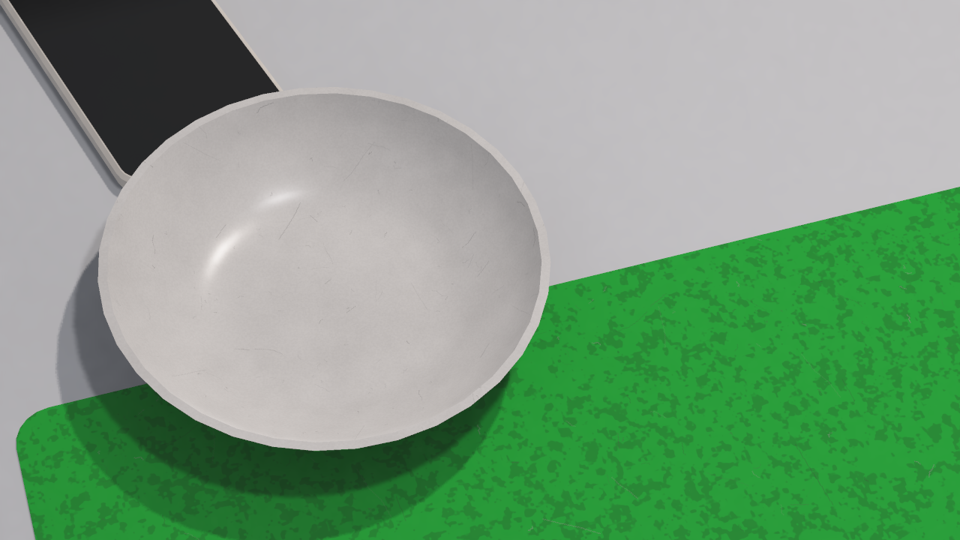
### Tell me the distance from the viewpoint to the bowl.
Measured from the camera, the bowl is 638 millimeters away.

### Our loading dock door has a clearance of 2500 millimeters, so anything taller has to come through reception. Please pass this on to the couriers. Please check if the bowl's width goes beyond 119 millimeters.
yes

